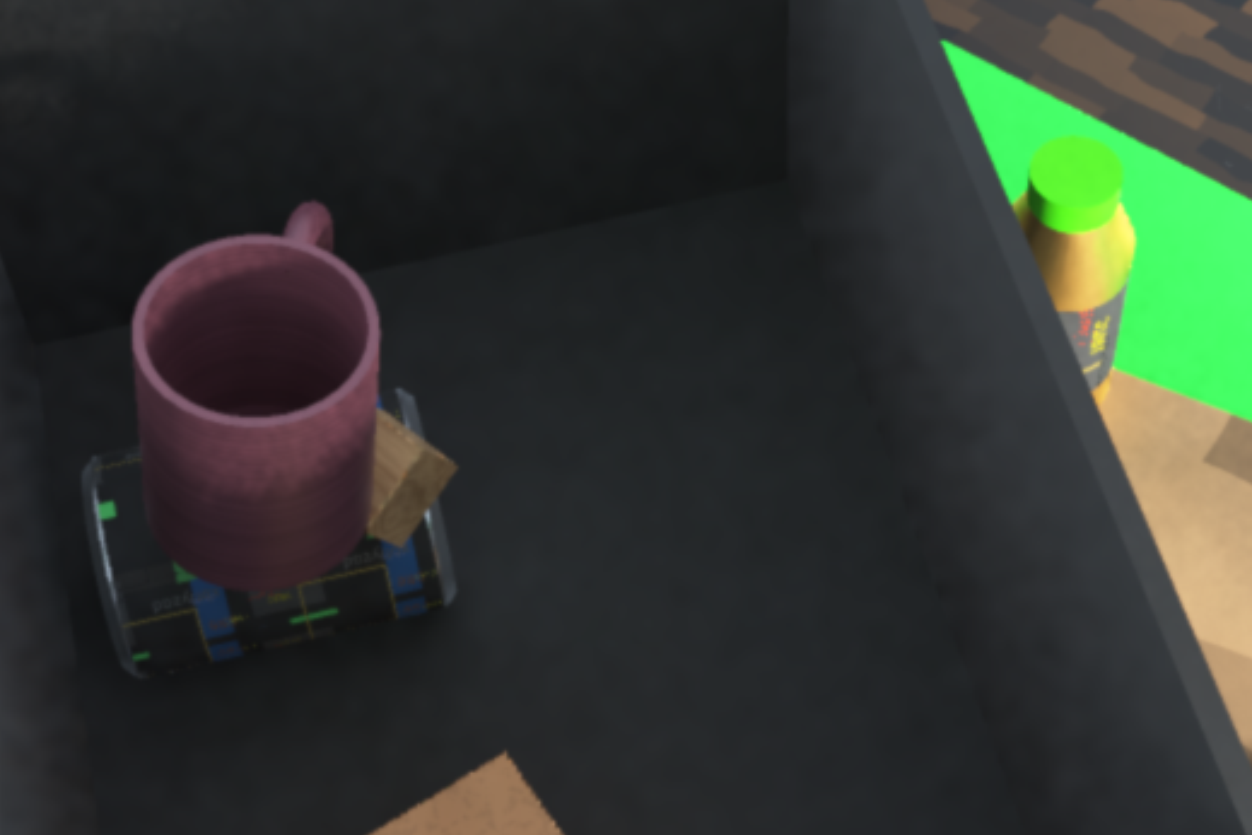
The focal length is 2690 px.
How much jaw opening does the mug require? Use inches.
~2.5 inches
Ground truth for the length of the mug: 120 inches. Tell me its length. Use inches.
It looks closer to 4 inches, so I'd double-check that 120 inches.
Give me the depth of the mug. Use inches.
~31.9 inches
